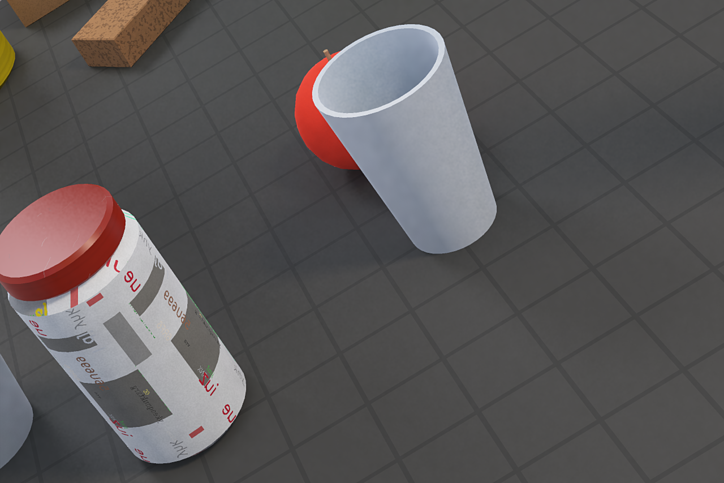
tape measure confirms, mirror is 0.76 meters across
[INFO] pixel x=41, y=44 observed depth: 1.065 meters
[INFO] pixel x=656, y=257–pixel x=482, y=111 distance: 0.173 meters
